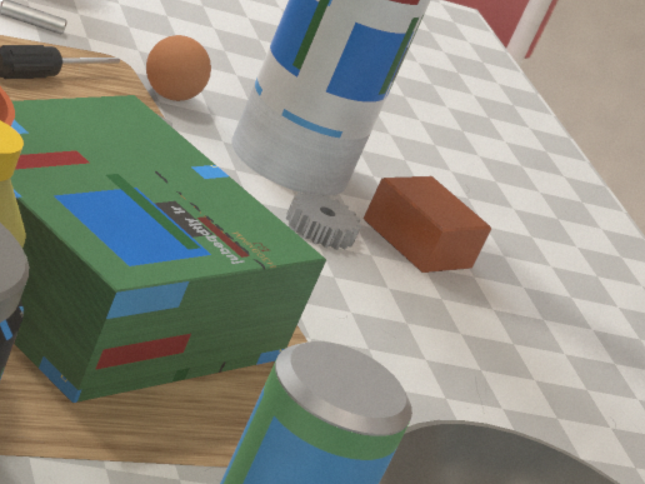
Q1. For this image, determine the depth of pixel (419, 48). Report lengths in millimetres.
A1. Approx. 1418 millimeters.

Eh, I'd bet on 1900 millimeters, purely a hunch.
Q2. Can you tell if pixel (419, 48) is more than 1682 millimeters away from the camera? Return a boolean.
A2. False

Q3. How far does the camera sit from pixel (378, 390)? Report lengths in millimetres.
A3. Approx. 674 millimeters.

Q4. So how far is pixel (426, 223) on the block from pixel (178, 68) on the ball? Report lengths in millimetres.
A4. Approx. 181 millimeters.

